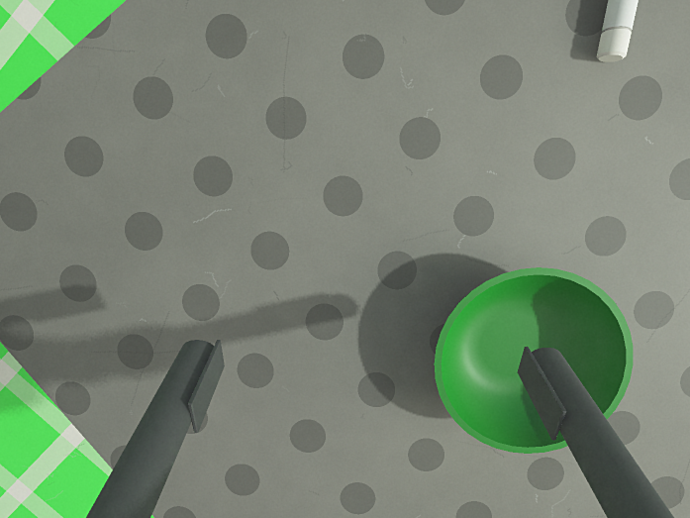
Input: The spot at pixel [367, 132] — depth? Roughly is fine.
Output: 19 centimetres.
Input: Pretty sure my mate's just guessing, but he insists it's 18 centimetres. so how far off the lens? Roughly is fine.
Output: 19 centimetres.
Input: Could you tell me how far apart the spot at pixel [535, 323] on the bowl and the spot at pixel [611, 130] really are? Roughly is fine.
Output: 9 centimetres.
